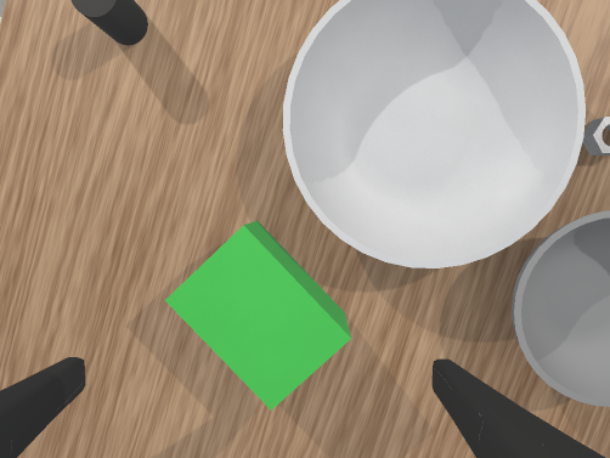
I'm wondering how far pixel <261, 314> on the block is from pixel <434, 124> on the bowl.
Around 117 mm.
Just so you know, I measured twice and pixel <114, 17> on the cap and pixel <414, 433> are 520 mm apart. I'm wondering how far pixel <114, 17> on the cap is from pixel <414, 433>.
520 mm.
